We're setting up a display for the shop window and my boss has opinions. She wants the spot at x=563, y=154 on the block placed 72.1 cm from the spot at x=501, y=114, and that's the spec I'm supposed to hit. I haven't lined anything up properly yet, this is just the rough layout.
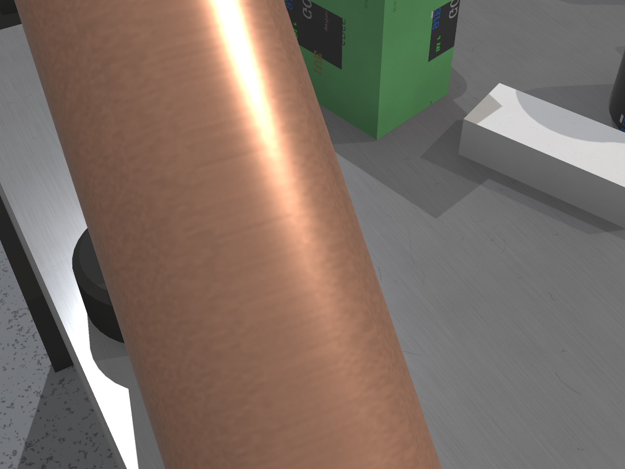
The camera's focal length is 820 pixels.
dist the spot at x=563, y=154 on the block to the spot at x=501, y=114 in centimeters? roughly 4.4 cm
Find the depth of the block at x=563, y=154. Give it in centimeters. roughly 43.1 cm
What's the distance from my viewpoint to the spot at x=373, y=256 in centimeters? roughly 41.7 cm
